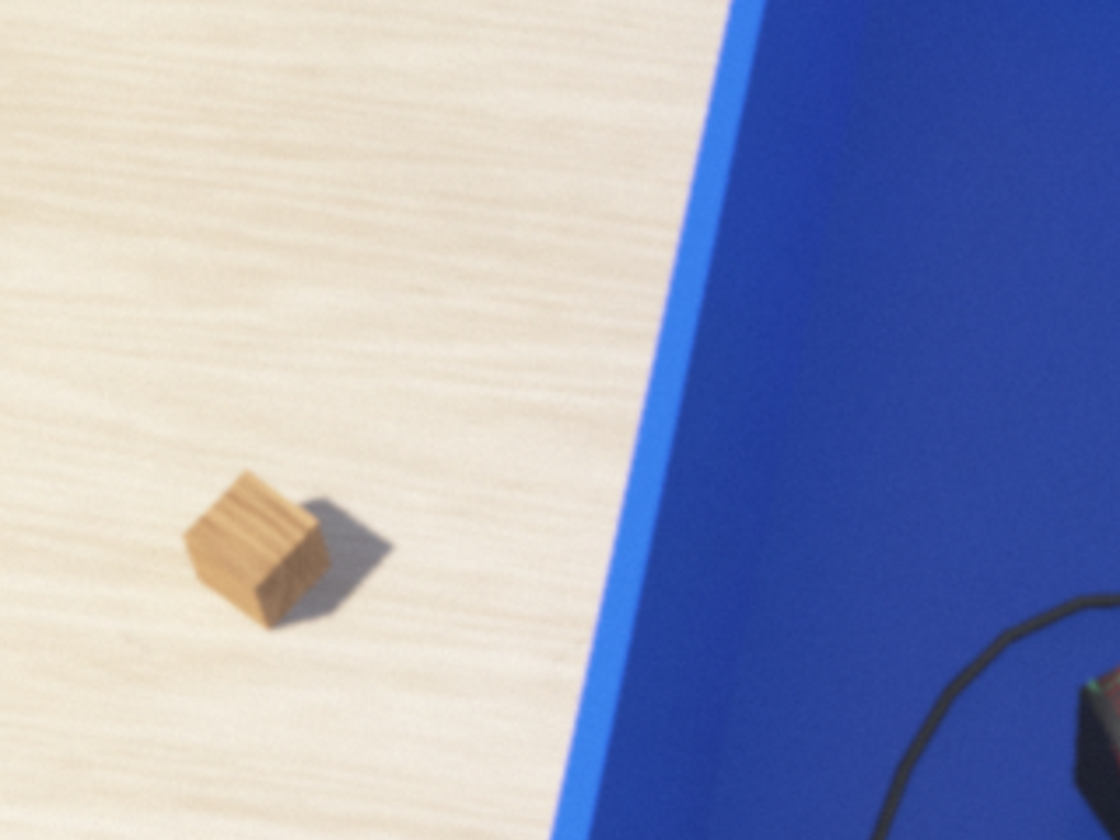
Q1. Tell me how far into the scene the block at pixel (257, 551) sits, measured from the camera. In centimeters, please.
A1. The distance between the lens and the block at pixel (257, 551) is 98cm.

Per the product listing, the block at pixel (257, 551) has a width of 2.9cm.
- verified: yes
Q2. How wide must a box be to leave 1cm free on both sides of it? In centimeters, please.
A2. It works out to 4.9cm.

